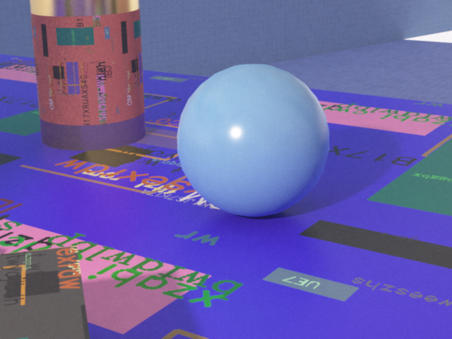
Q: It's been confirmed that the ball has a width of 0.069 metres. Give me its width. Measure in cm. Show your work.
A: True size ≈ 6.9 cm (as stated)
So the width is 6.9 cm.
